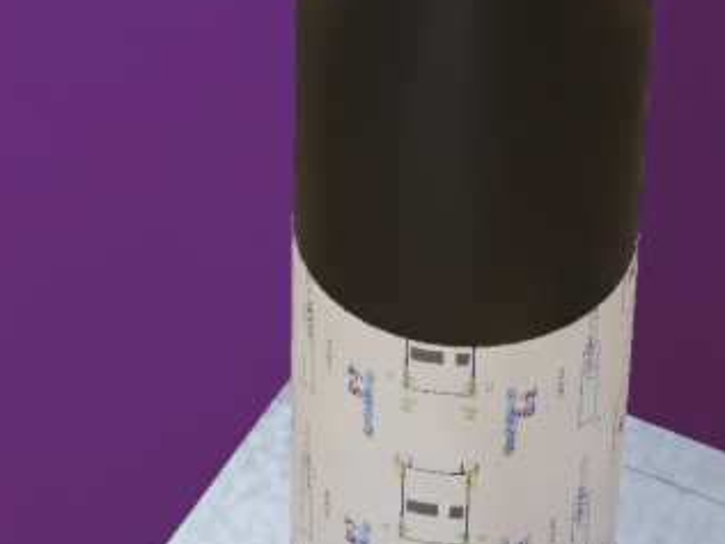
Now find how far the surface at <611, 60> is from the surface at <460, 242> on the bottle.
about 0.06 m
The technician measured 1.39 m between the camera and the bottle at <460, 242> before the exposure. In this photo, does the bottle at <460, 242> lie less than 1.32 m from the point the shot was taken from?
no
